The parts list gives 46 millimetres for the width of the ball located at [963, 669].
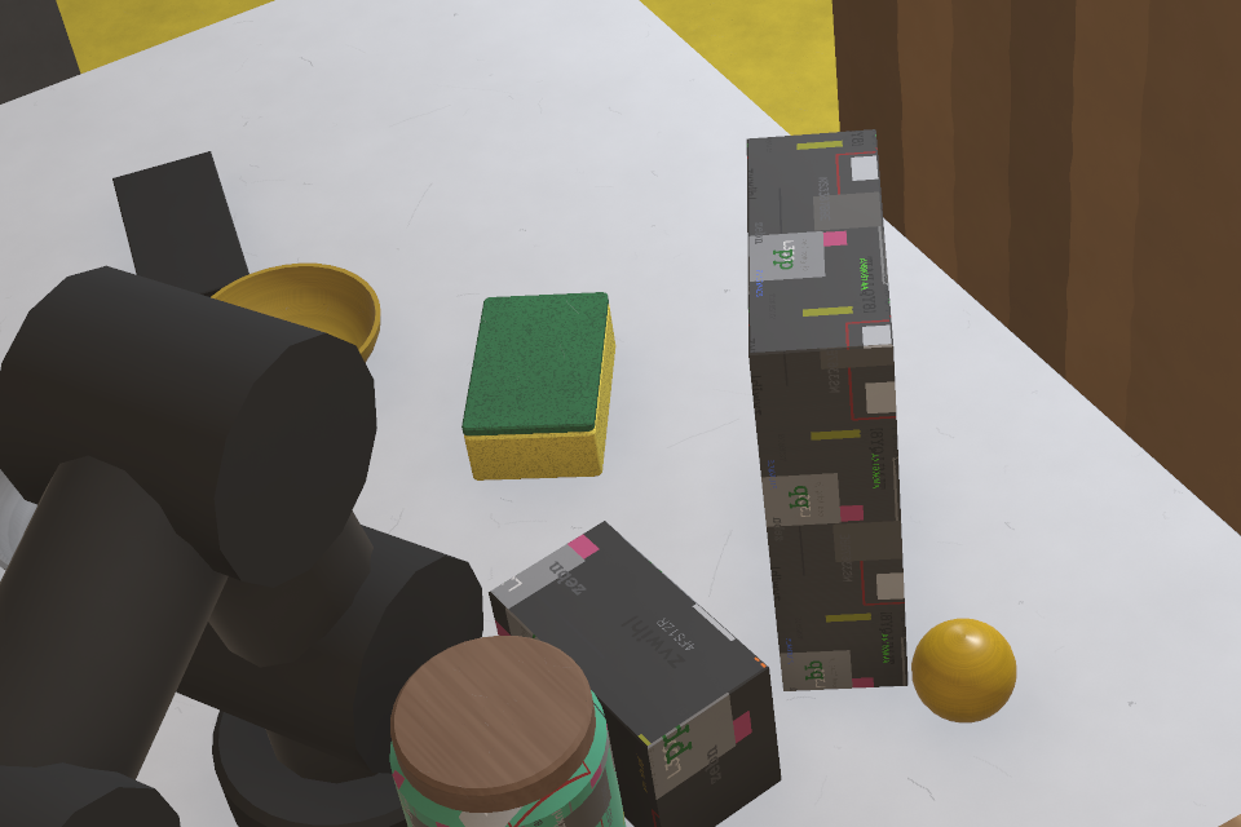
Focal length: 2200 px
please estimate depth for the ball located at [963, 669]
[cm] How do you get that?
Actual size ≈ 4.6 cm (as stated)
Edge pixels: (926, 633), (1000, 707)
Size in the image = √((1000 - 926)² + (707 - 633)²) = 105 px
Distance from the camera = focal length × actual size / size in the image = 2200 × 4.6 / 105 = 96.4 cm
